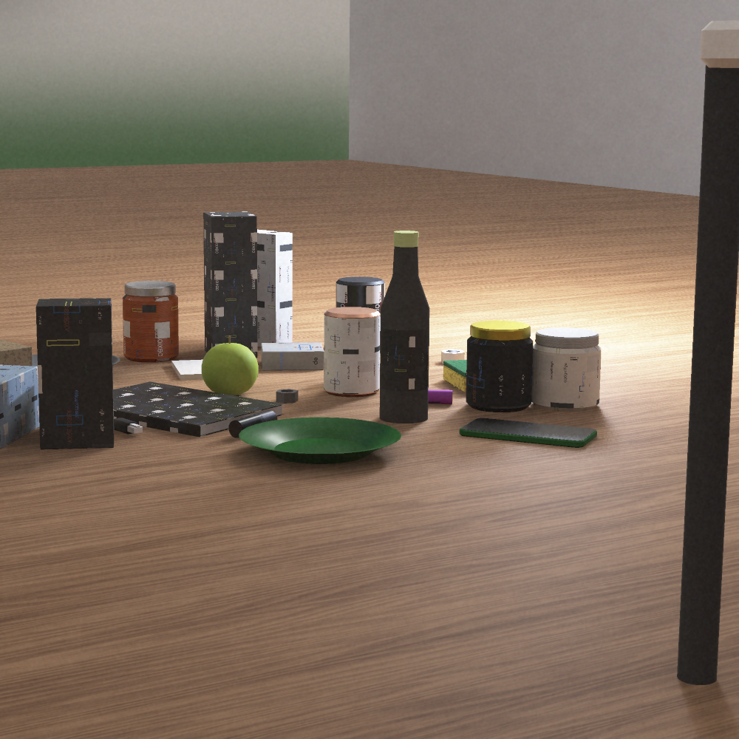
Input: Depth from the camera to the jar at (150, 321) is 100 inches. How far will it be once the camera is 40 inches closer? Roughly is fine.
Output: 60 inches
